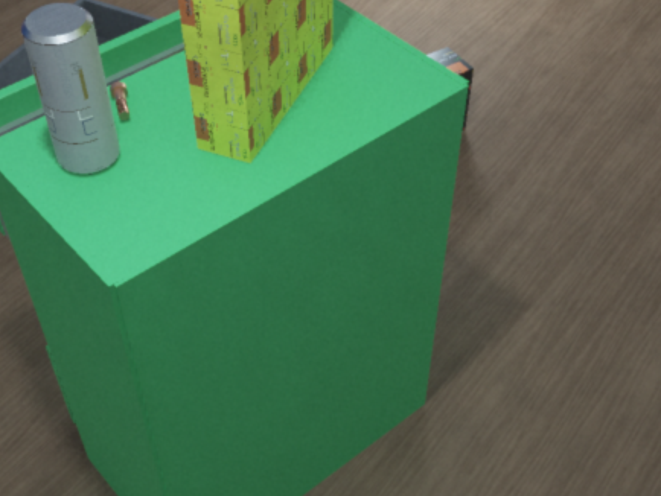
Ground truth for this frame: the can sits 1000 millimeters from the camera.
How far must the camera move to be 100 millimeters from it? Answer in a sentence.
That comes to 900 millimeters.
